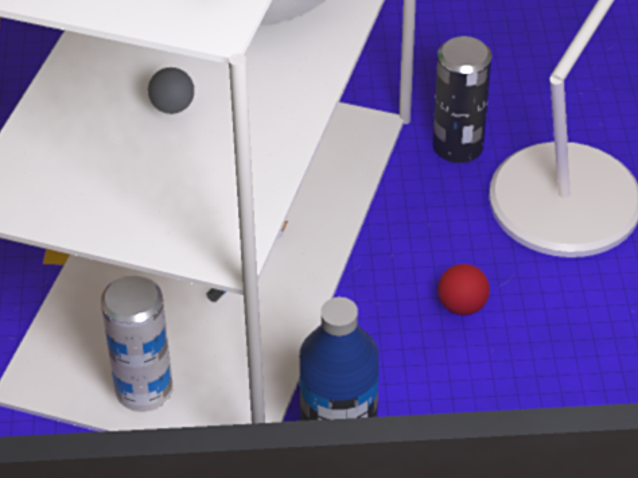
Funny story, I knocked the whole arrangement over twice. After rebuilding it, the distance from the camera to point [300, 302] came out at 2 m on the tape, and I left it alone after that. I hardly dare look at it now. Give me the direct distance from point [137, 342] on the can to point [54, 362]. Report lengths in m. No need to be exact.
0.2 m
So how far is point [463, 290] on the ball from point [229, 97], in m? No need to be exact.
0.4 m
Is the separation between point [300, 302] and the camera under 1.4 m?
no
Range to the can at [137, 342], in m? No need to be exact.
1.8 m
